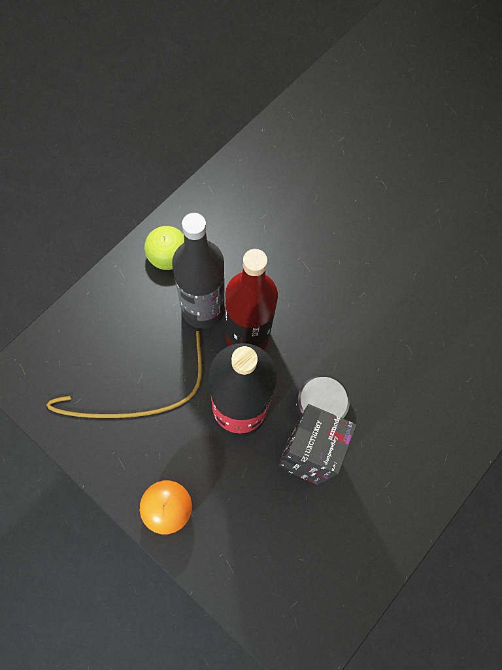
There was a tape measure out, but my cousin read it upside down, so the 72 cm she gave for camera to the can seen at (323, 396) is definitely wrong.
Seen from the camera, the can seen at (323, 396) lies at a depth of 95.7 cm.
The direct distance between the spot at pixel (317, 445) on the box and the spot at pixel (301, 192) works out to 54 cm.
